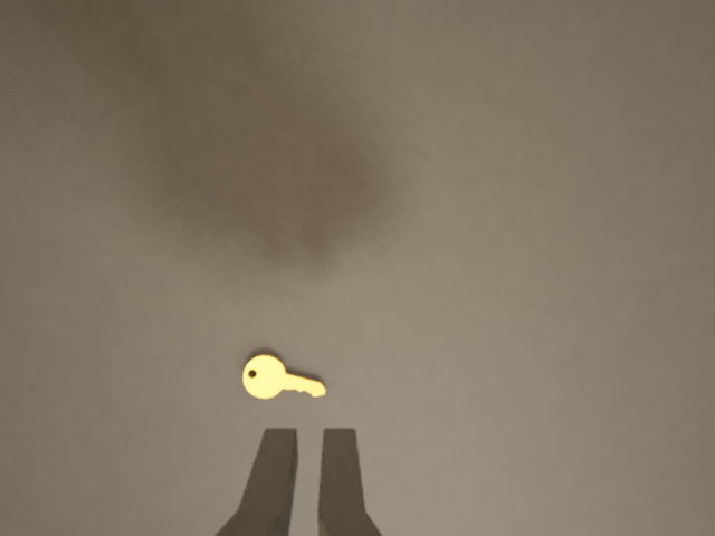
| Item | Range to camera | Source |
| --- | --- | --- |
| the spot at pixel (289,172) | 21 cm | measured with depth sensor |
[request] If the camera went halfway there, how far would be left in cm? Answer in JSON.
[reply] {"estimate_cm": 10.5}
